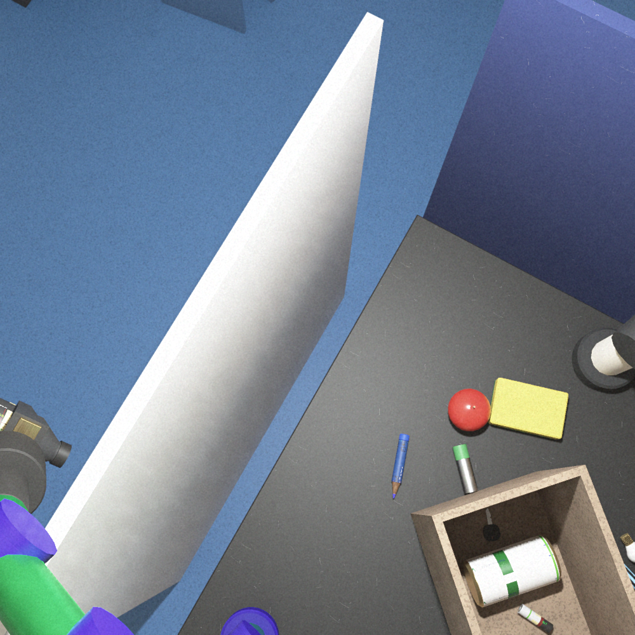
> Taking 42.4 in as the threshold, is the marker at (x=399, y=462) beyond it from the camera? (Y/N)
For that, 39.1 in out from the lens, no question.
N.
